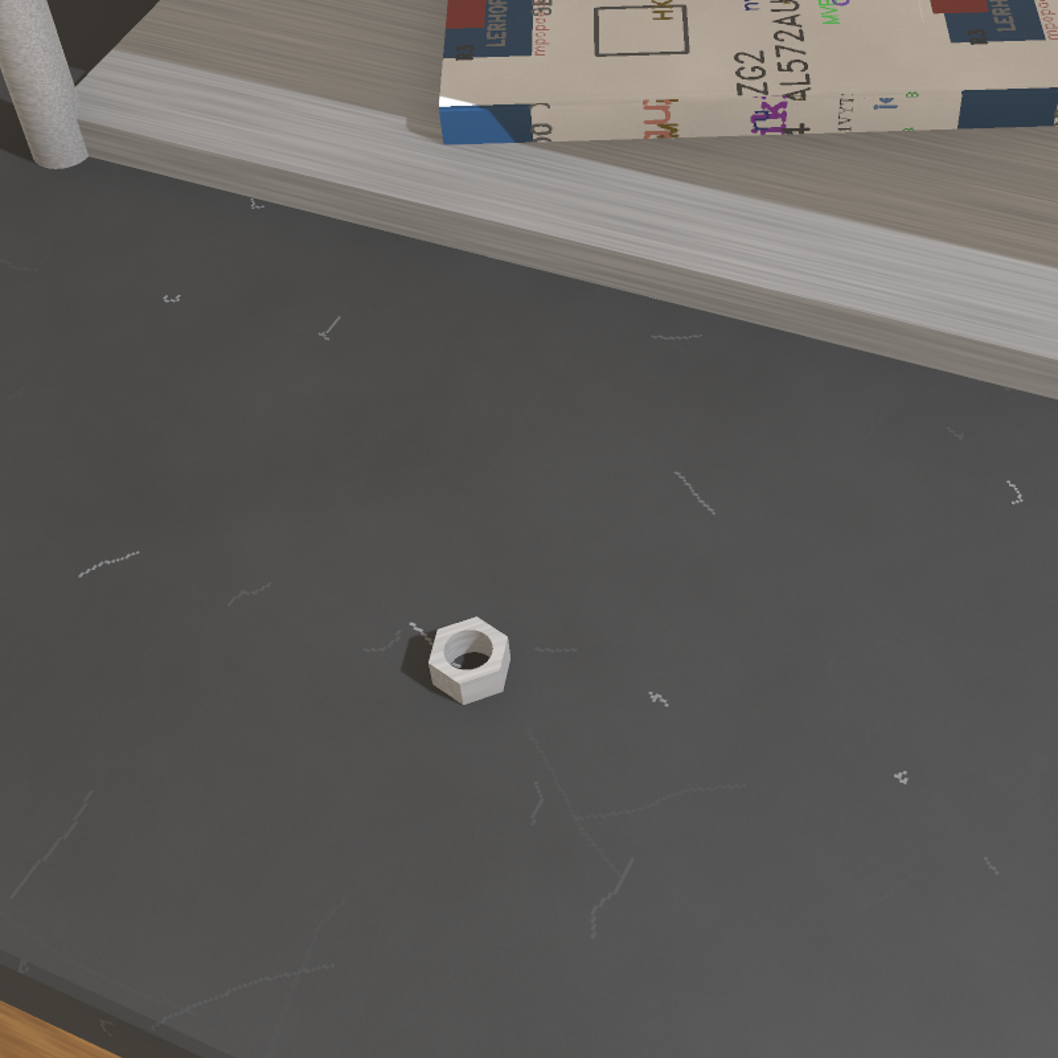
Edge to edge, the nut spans 18 millimeters.
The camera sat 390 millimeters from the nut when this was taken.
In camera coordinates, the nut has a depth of 390 millimeters.
